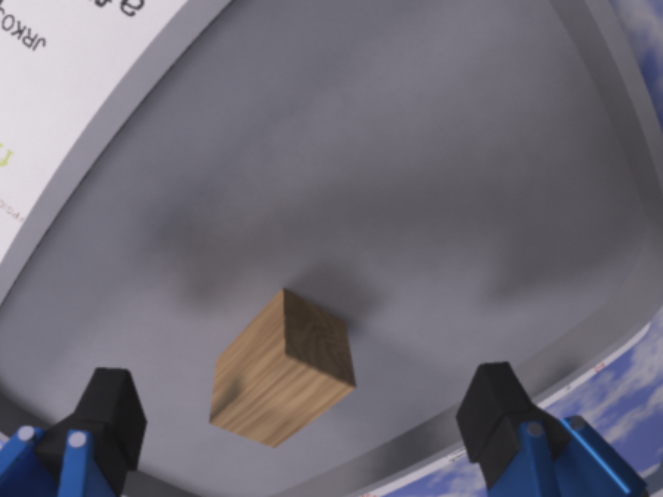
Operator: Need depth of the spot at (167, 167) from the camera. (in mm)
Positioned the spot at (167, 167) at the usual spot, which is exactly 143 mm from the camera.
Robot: 143 mm
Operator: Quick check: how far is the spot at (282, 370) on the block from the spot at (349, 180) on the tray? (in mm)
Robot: 69 mm
